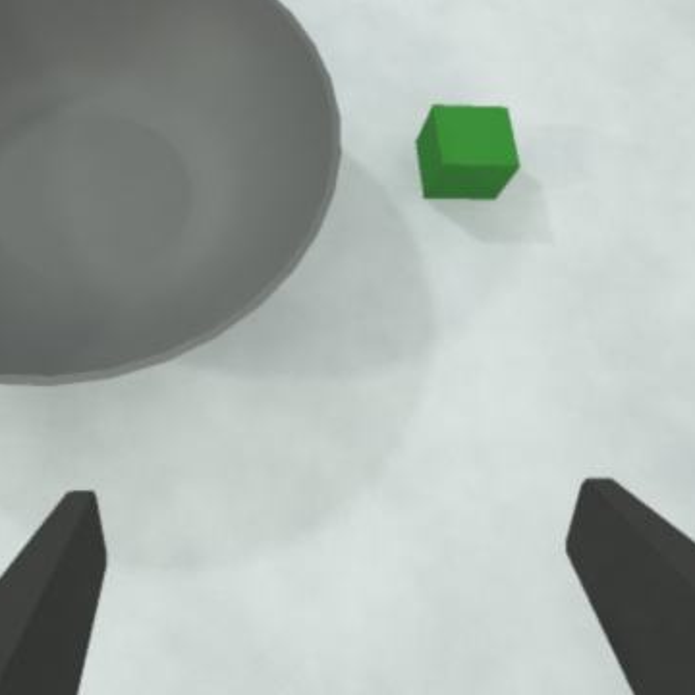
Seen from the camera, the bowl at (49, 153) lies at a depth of 23.9 centimetres.
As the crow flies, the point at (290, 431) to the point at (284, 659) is 7.6 centimetres.
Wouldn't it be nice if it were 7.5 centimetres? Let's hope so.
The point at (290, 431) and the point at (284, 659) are 7.6 centimetres apart.
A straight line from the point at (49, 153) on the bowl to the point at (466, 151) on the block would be 17.3 centimetres long.
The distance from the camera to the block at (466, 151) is 25.4 centimetres.
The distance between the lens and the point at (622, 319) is 27.1 centimetres.
